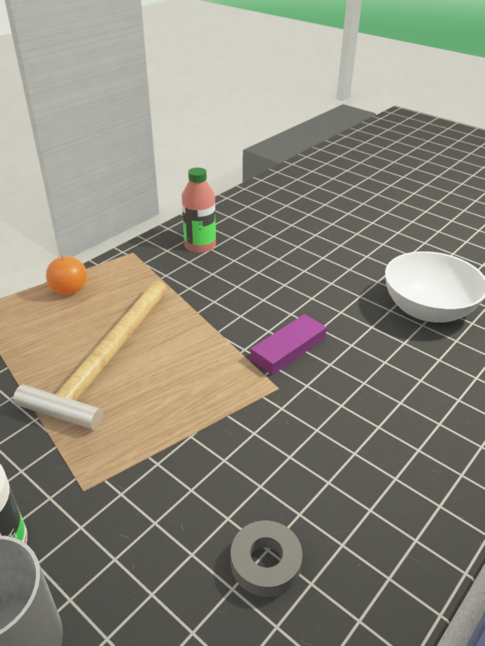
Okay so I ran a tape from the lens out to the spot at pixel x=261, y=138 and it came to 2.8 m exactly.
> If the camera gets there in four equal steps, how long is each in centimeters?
70
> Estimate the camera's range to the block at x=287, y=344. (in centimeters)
68.9
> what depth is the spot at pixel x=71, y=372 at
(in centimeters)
67.4
